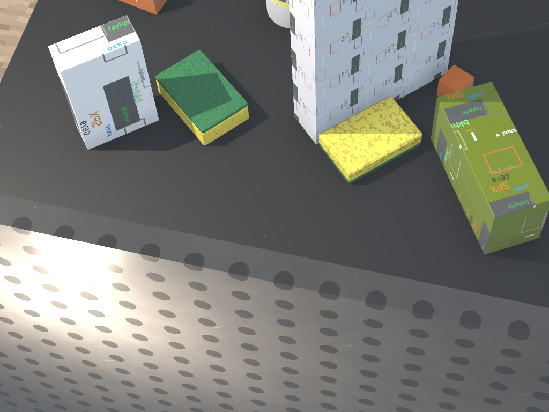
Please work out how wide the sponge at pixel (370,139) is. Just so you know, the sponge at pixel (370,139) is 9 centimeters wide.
9 centimeters
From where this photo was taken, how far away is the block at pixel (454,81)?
166 centimeters
